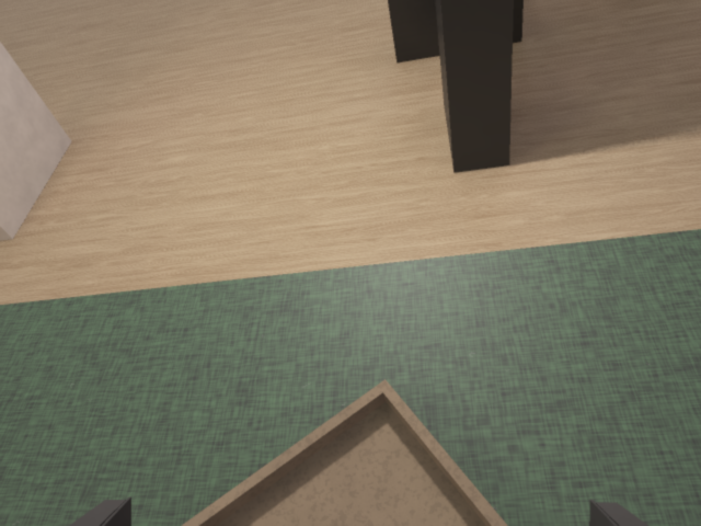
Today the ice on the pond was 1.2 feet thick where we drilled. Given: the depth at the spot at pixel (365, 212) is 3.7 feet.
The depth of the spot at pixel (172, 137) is 4.8 feet.
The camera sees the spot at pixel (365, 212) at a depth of 3.7 feet.
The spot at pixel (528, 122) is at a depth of 4 feet.
